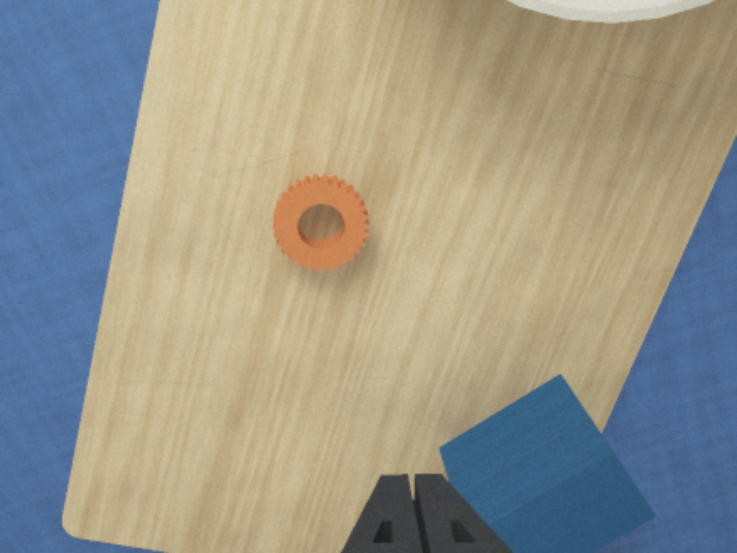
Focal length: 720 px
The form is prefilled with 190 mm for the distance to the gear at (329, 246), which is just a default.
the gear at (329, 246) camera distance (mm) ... 246
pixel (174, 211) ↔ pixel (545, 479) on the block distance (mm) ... 155
